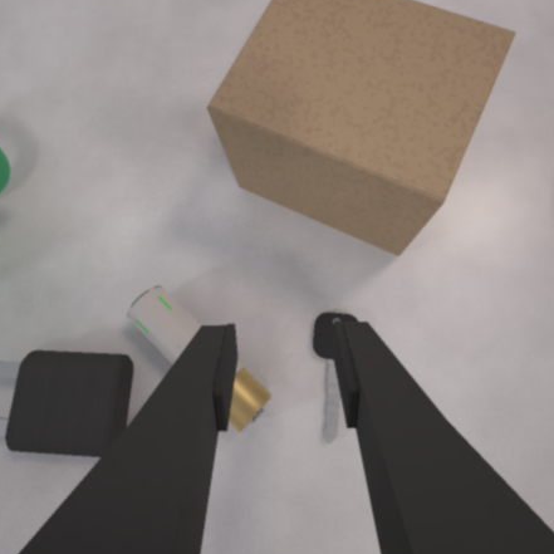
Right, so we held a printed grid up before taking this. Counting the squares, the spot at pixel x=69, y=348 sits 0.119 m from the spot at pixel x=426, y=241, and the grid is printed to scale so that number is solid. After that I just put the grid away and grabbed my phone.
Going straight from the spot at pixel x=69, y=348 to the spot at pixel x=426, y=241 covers 0.119 m.
